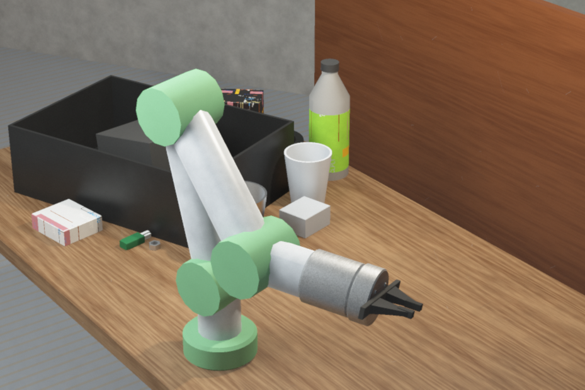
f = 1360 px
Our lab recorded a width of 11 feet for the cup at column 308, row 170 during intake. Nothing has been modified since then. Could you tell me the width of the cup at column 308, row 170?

11 feet can't be right. It looks like about 0.2 feet.

